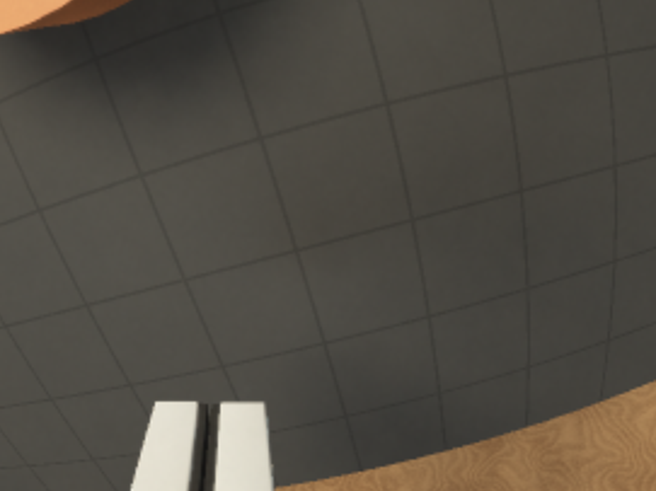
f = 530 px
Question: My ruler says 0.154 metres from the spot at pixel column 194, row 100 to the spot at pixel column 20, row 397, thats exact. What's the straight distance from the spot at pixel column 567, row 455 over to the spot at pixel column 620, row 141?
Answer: 0.431 metres

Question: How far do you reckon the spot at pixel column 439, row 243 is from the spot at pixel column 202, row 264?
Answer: 0.082 metres

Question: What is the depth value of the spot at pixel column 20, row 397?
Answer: 0.197 metres

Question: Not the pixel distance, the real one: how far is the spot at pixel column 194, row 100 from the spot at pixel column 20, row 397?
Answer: 0.154 metres

